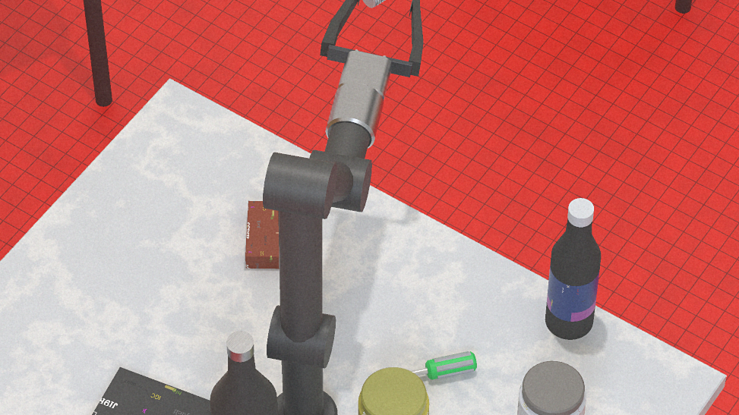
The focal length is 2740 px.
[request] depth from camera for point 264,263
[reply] 3.43 metres
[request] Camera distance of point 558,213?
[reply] 4.45 metres
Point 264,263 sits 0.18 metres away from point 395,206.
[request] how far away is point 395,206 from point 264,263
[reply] 0.18 metres
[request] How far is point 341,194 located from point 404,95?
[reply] 1.46 metres
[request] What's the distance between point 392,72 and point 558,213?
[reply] 1.15 metres
